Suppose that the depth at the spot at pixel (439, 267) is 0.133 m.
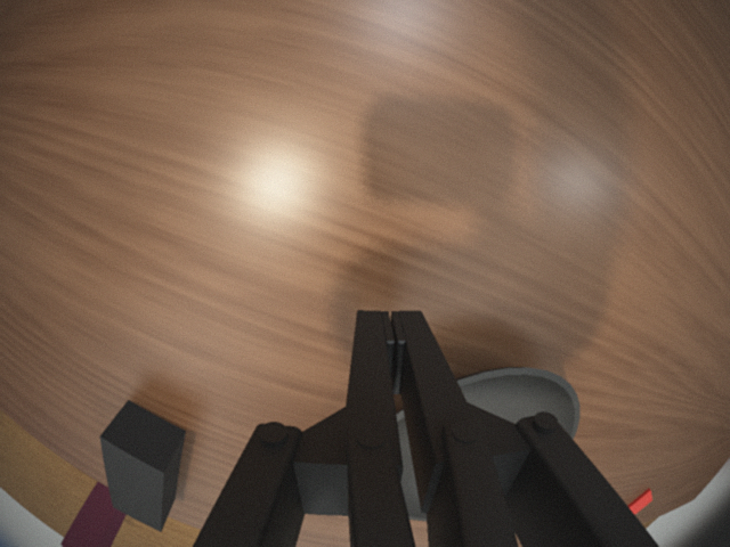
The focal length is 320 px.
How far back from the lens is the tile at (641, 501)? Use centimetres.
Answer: That's 24.4 cm.
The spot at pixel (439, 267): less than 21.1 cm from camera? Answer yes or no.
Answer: Yes
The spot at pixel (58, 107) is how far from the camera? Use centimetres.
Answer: The camera is 9.8 cm from the spot at pixel (58, 107).
